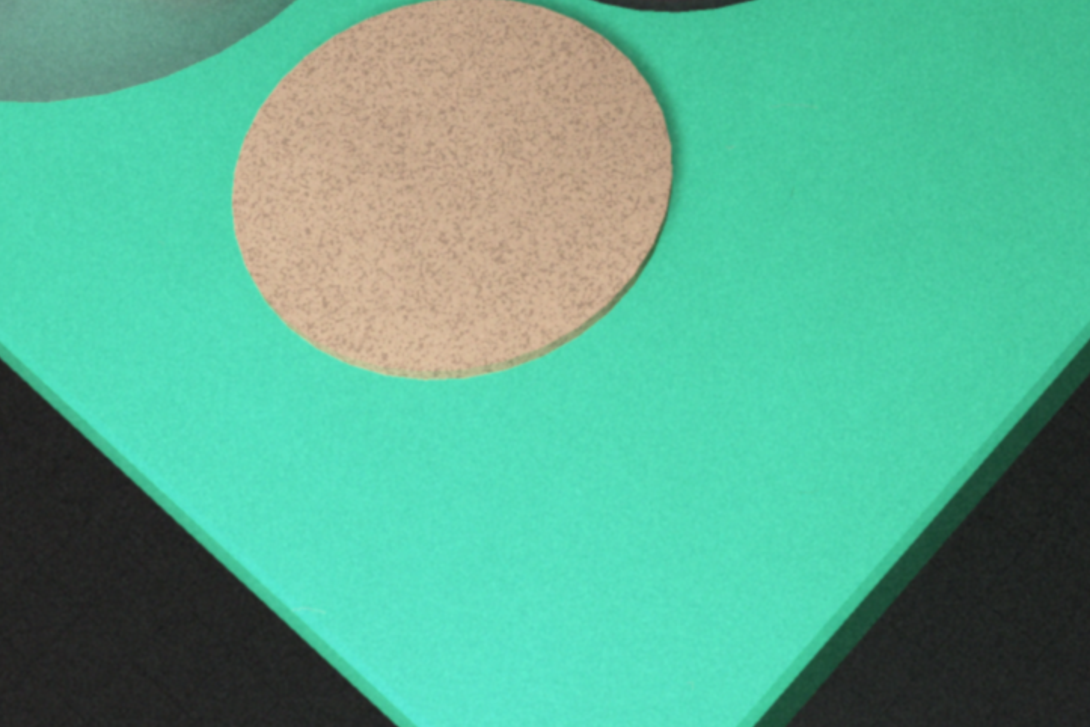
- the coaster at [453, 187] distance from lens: 415 mm
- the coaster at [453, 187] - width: 99 mm
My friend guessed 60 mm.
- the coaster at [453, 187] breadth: 99 mm
